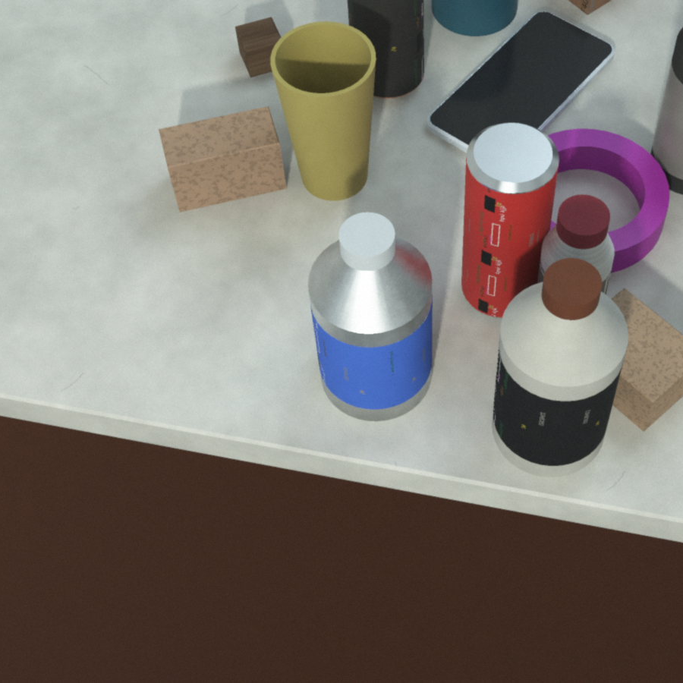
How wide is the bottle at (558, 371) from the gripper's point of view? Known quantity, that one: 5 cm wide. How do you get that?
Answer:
Actual span ≈ 5.0 cm (from the question)
No estimate is needed, so the answer is 5.0 cm.
